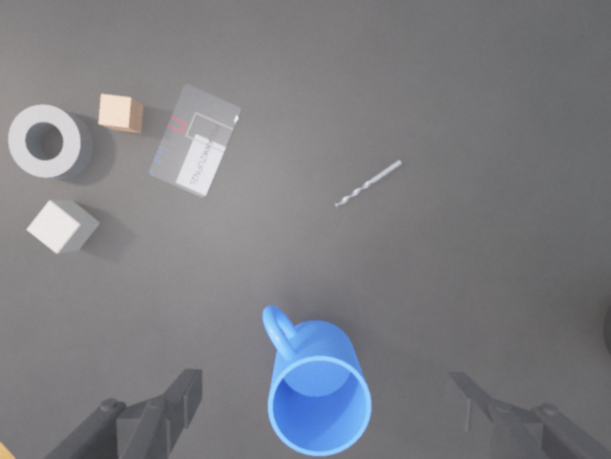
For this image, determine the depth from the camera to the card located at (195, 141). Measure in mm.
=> Around 326mm
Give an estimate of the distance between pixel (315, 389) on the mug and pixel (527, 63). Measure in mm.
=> Around 347mm
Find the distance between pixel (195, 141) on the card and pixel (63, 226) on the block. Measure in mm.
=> Around 127mm
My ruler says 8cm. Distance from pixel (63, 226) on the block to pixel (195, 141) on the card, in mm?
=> 80mm
